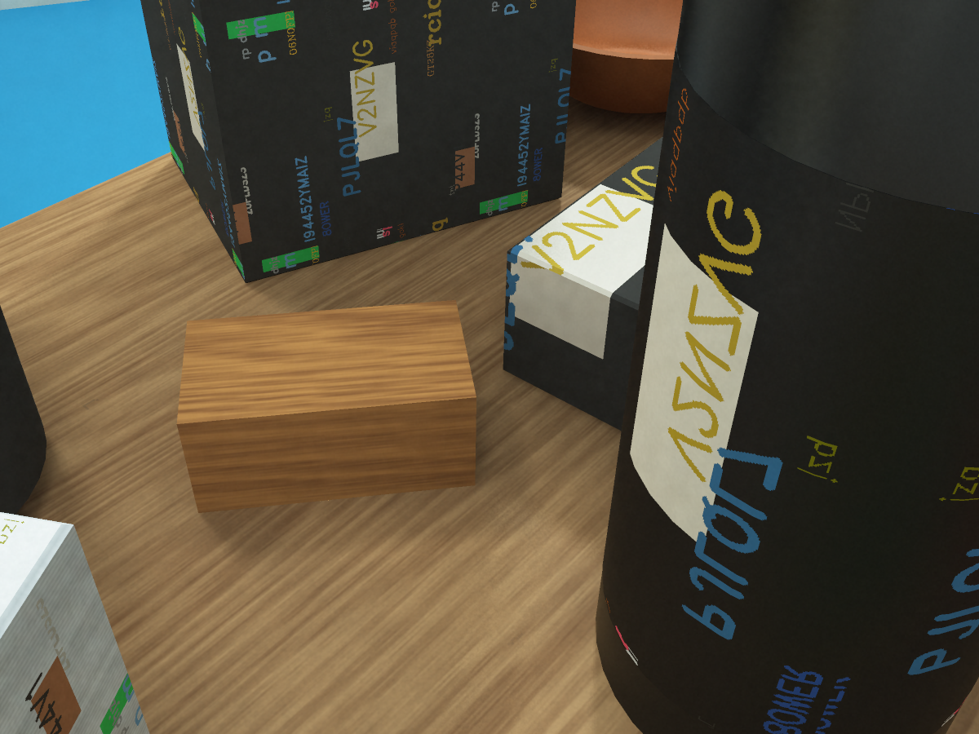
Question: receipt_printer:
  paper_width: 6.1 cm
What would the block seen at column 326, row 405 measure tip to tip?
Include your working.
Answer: Depth ≈ 20.1 cm
Opposite edges: (177, 418), (475, 393)
Size in pixels = √((475 − 177)² + (418 − 393)²) = 299 px
Focal length ≈ 1060 px
Physical size = depth × size in pixels / focal length = 20.1 × 299 / 1060 = 5.7 cm
